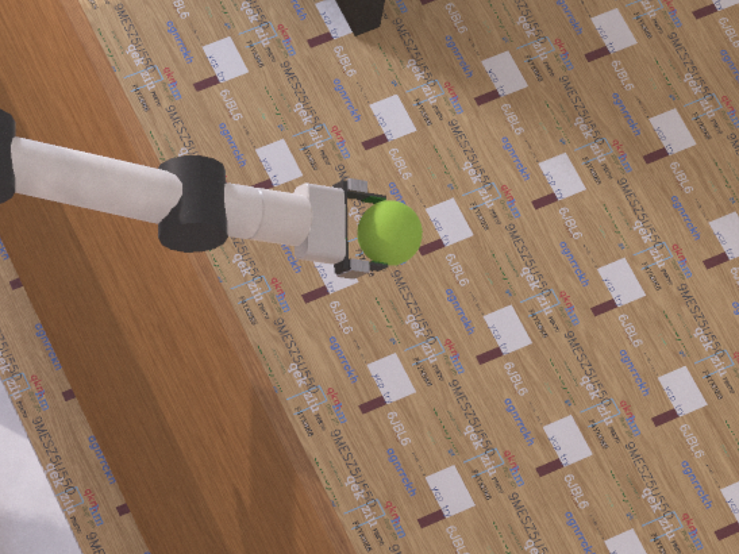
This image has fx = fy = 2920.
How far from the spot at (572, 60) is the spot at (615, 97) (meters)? 0.1 meters.
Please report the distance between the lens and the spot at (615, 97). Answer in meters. 4.7 meters.
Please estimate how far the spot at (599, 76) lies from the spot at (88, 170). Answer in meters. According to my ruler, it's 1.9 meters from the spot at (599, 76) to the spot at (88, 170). 1.9 meters.
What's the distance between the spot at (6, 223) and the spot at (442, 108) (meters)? 0.8 meters.
